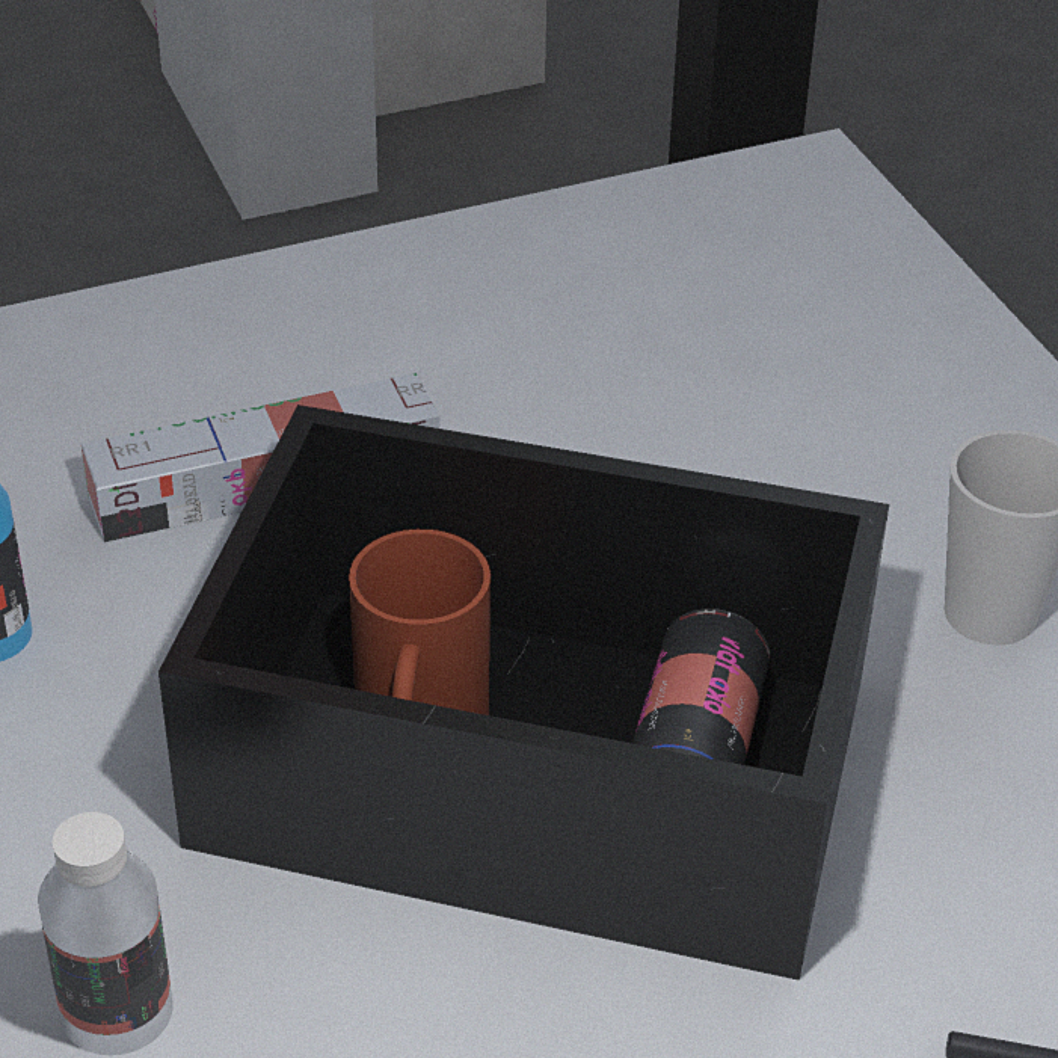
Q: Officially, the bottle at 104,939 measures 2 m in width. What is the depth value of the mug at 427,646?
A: 43.2 inches
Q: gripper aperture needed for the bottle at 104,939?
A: It looks closer to 2 inches, so I'd double-check that 2 m.
